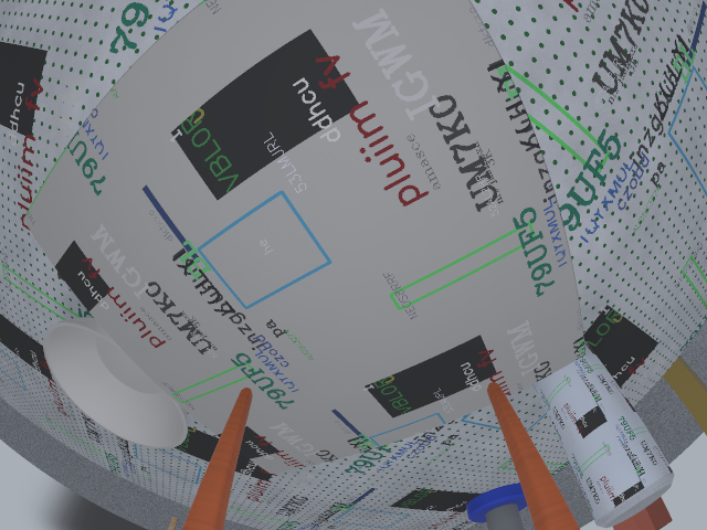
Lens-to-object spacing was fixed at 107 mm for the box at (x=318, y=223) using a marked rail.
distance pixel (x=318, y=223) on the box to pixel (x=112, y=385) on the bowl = 328 mm
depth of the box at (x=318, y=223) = 107 mm
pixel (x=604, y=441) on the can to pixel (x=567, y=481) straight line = 3122 mm
